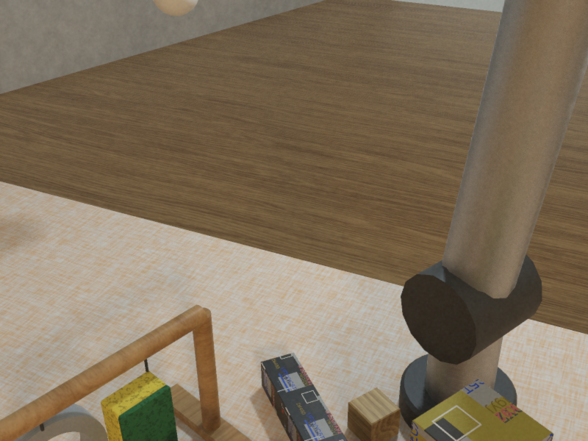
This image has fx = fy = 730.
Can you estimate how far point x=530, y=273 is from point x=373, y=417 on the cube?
0.223 m
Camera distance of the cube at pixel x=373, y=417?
0.779 m
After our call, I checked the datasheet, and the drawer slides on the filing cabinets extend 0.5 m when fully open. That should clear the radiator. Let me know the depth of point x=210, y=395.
0.776 m
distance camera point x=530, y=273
0.741 m
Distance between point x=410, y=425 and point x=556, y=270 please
1.665 m
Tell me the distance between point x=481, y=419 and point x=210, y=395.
0.326 m
